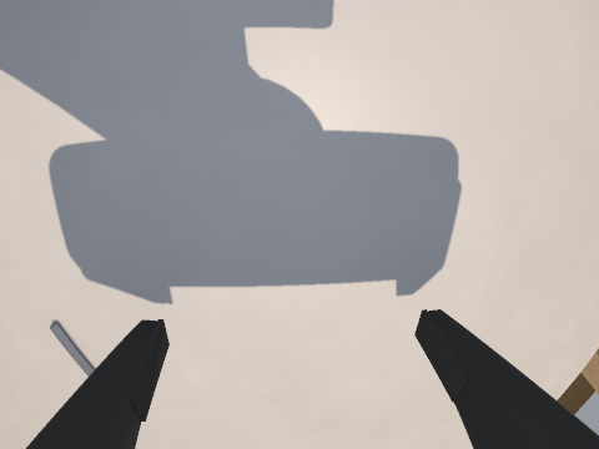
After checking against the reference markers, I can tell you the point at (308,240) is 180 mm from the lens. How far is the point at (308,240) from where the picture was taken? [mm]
180 mm
